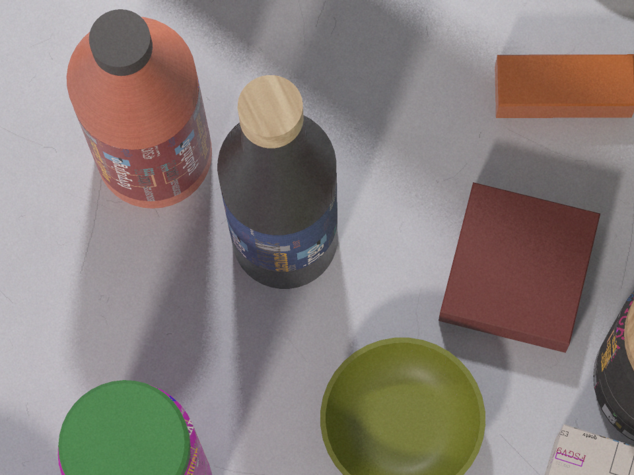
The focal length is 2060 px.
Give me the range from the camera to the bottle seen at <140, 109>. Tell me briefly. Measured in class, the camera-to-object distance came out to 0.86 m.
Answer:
Depth: 0.86 m.
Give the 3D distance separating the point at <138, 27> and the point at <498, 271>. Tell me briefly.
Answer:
Straight line: 0.216 m.
